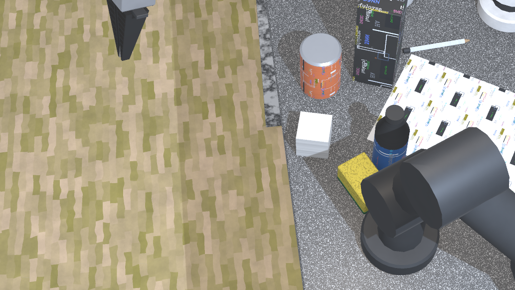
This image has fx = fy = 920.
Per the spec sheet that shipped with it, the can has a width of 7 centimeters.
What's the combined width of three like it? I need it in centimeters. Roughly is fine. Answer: 21 centimeters
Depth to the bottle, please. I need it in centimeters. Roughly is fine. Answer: roughly 147 centimeters
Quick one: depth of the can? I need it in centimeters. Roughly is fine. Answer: roughly 157 centimeters
